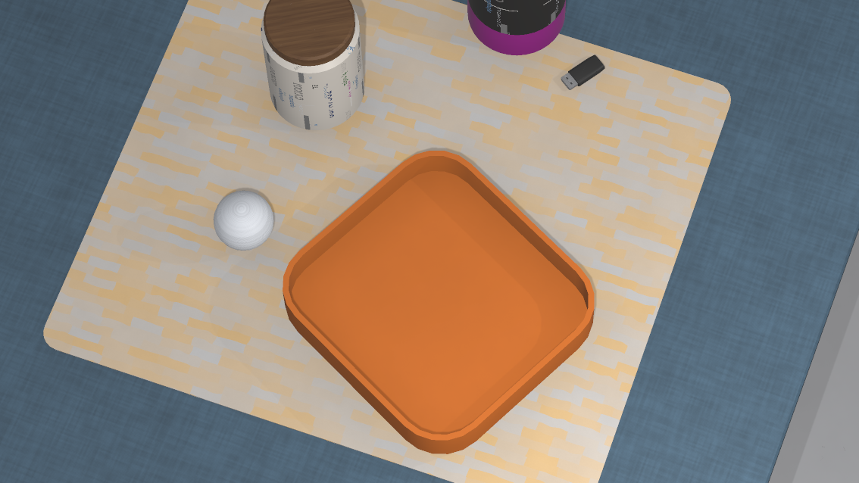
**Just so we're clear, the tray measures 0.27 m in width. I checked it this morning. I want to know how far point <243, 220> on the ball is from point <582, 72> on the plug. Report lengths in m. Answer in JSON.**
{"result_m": 0.4}

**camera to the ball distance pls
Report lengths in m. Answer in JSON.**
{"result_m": 3.03}

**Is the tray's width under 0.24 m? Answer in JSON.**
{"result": false}

